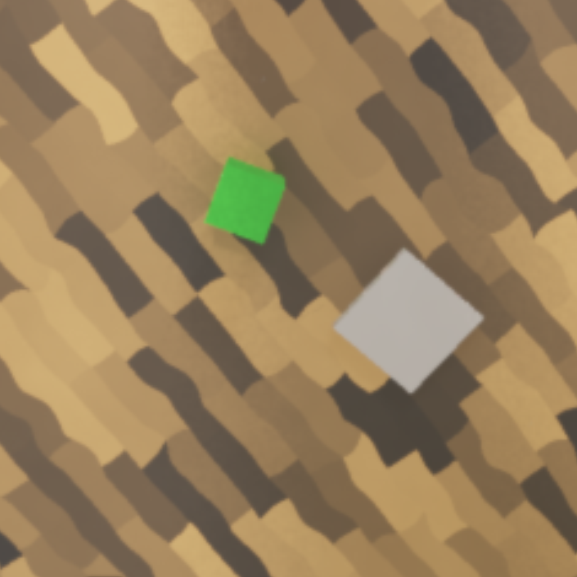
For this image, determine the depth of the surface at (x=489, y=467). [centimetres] 47.1 centimeters
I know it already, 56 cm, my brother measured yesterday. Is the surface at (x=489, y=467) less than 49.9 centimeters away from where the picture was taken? no
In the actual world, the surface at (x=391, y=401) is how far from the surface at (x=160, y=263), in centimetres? 16.7 centimeters
